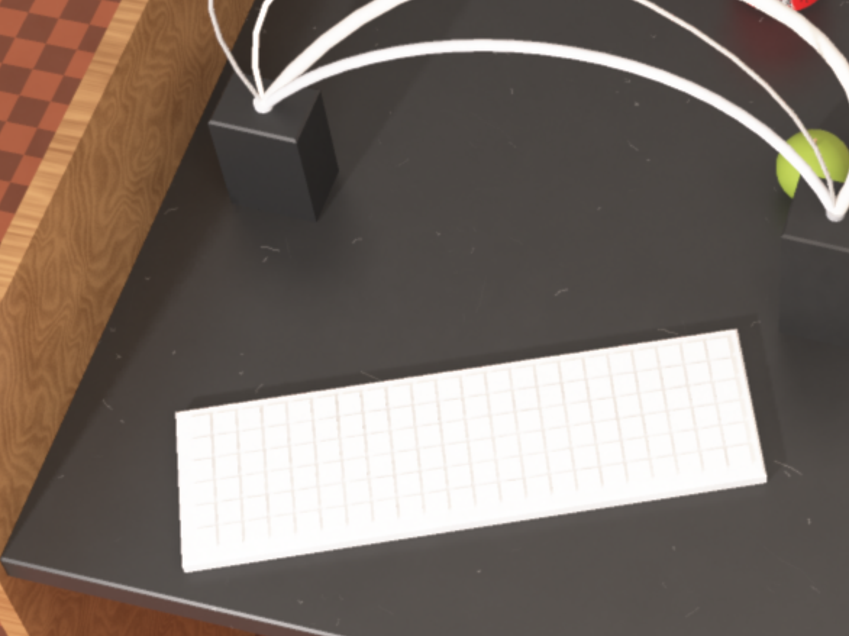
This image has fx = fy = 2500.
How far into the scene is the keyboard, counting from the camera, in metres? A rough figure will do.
1.9
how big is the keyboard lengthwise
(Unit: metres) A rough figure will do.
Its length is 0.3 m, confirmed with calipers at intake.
0.3
